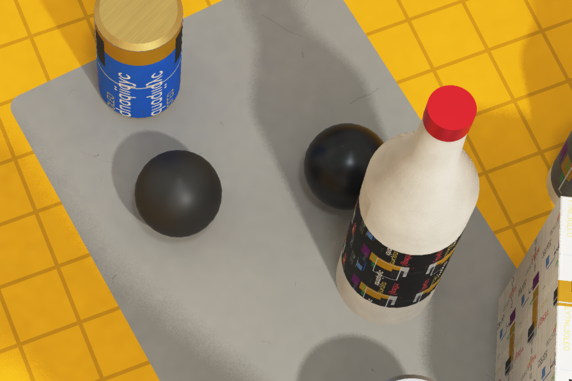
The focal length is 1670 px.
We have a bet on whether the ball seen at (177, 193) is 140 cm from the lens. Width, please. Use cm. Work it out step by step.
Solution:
Distance from the camera ≈ 126.0 cm
Edges: (135, 193), (221, 193)
Size in the image = 221 − 135 = 86 px
Physical size = distance from the camera × size in the image / focal length = 126.0 × 86 / 1670 = 6.5 cm
